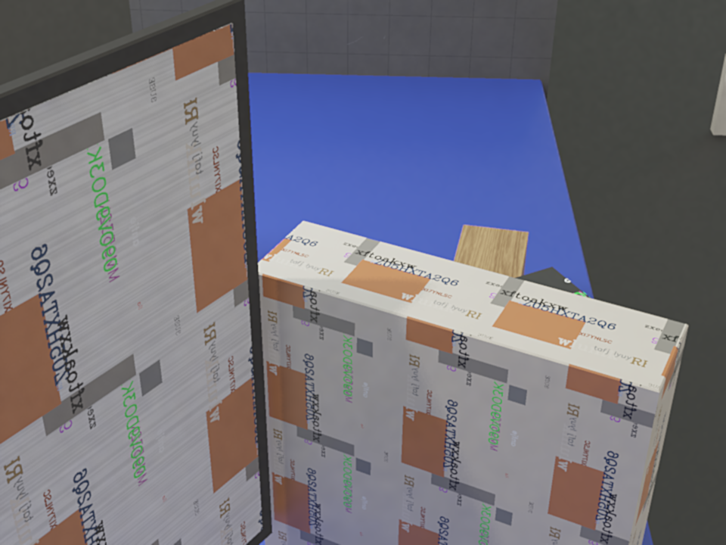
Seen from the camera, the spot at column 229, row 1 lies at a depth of 46.5 cm.
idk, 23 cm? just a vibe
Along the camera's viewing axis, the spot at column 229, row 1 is 46.5 cm out.
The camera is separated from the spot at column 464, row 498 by 57.2 cm.
